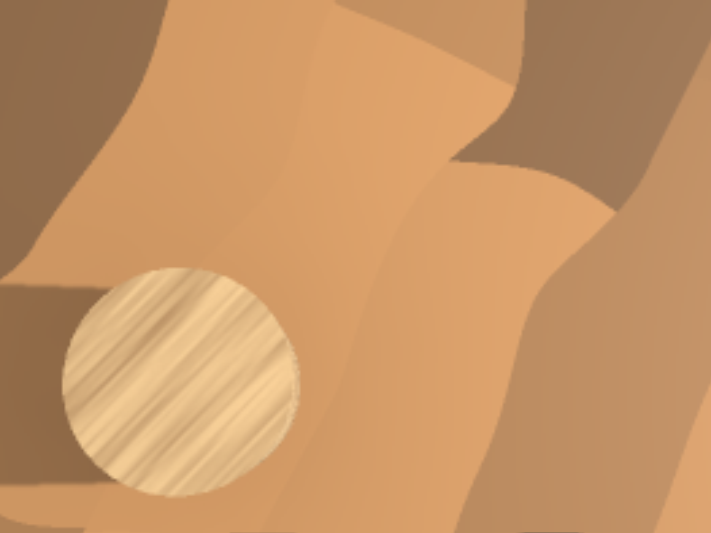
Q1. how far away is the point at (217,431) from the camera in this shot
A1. about 193 millimeters

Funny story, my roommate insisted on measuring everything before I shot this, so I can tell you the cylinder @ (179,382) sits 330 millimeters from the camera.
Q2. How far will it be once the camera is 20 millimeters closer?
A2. 310 millimeters

